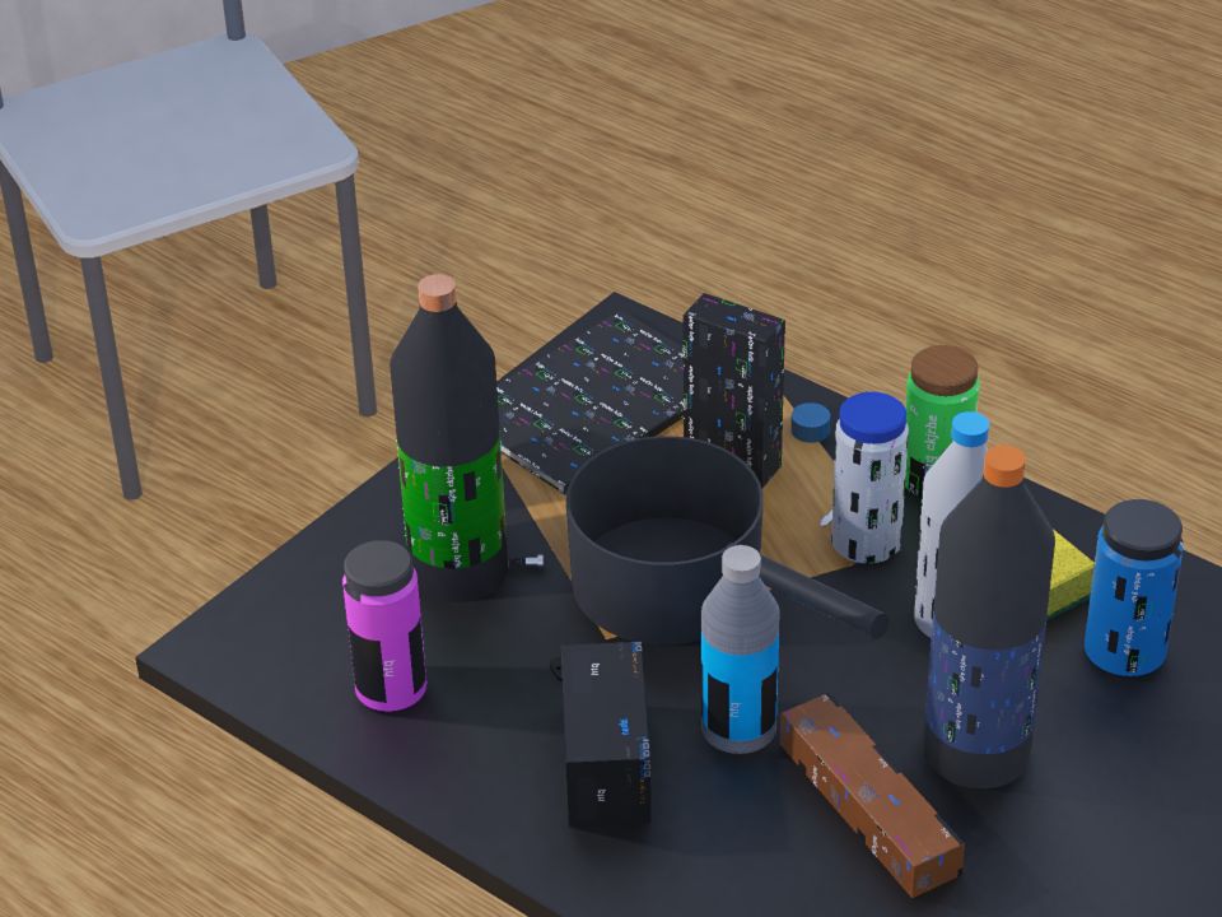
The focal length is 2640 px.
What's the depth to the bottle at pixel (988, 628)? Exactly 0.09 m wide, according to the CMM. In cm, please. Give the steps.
Actual size ≈ 9.0 cm (given)
Endpoints: (933, 611), (1045, 621)
Size in the image = sqrt((1045 - 933)^2 + (621 - 611)^2) = 112 px
Depth = focal length * actual size / size in the image = 2640 * 9.0 / 112 = 212.1 cm
